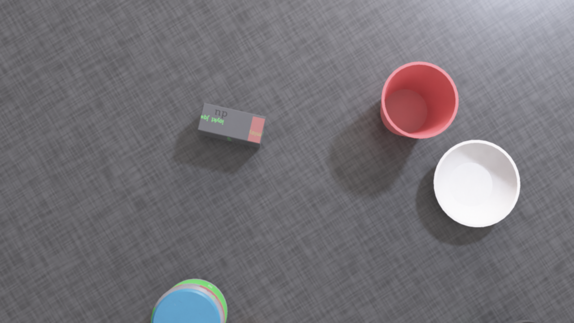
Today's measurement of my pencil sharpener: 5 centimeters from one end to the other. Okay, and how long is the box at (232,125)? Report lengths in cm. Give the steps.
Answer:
Depth: about 86.2 cm
Edge pixels: (200, 118), (263, 132)
Span in the image = sqrt((263 - 200)^2 + (132 - 118)^2) = 65 px
Focal length: about 760 px
True span = depth * span in the image / focal length = 86.2 * 65 / 760 = 7.4 cm
